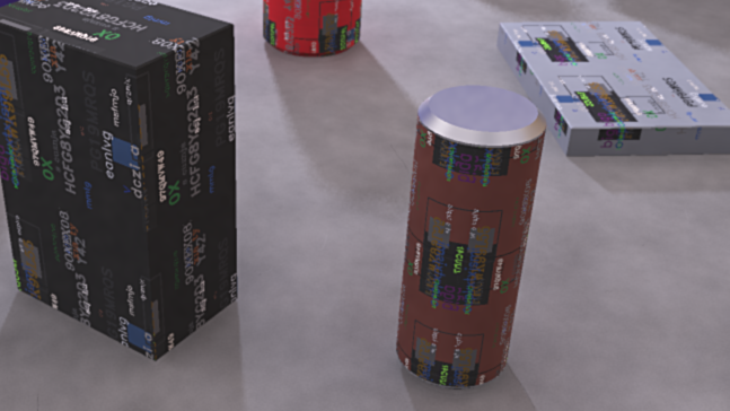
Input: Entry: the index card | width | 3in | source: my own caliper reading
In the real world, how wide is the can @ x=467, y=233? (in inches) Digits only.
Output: 2
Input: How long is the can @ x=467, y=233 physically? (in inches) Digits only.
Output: 5.5
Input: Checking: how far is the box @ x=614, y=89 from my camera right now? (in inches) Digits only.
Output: 27.8
